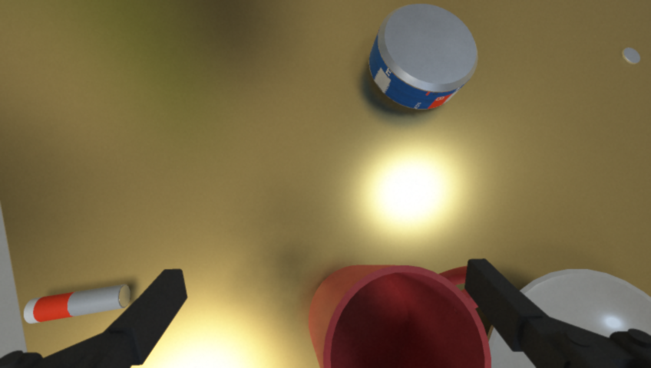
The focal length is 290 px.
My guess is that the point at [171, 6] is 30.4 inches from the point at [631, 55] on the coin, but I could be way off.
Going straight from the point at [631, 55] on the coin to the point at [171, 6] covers 18 inches.
